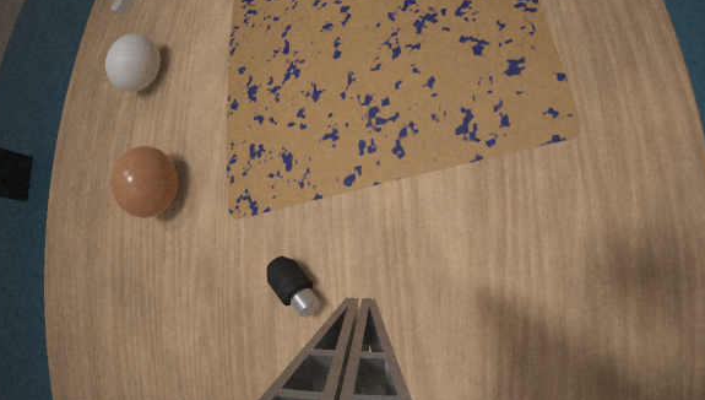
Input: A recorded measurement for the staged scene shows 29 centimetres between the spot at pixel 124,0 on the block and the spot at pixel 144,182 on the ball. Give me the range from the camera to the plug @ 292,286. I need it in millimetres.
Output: Approx. 212 mm.
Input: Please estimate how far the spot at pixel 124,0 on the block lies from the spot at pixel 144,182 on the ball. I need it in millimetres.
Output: 290 mm.
